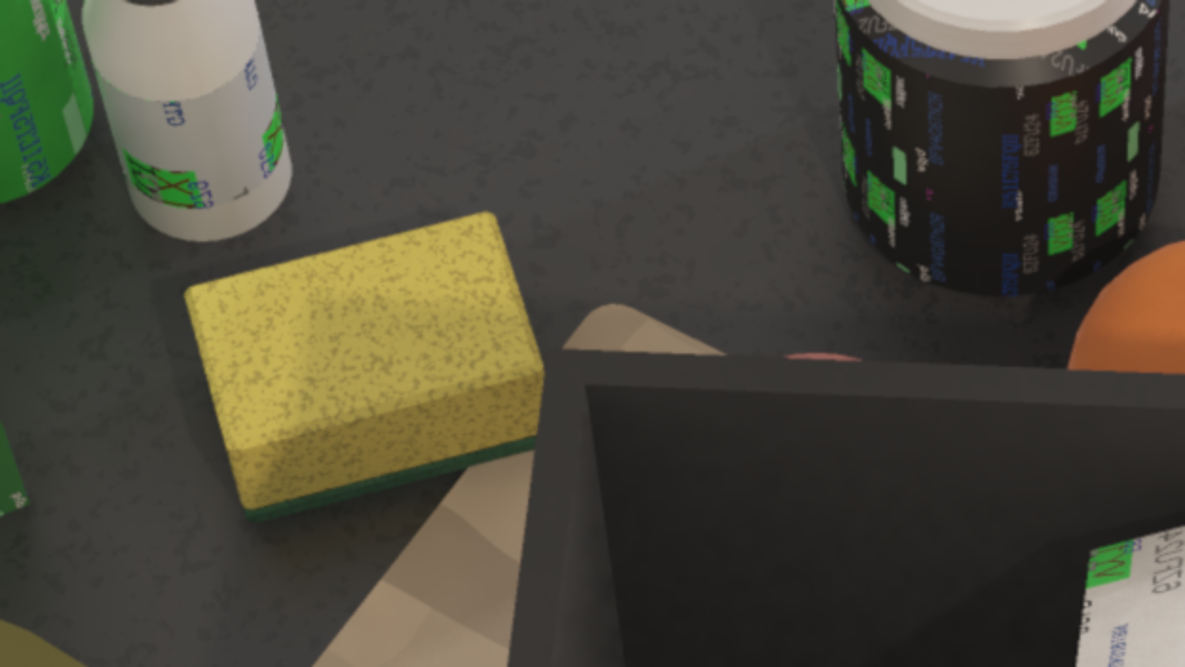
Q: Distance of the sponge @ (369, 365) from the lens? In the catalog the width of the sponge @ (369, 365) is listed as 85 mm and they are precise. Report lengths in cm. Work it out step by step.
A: True span = 8.5 cm (given)
Edge pixels: (216, 406), (528, 324)
Apparent span = sqrt((528 - 216)^2 + (406 - 324)^2) = 323 px
Focal length: about 4330 px
Distance from the camera = focal length * true span / apparent span = 4330 * 8.5 / 323 = 113.9 cm
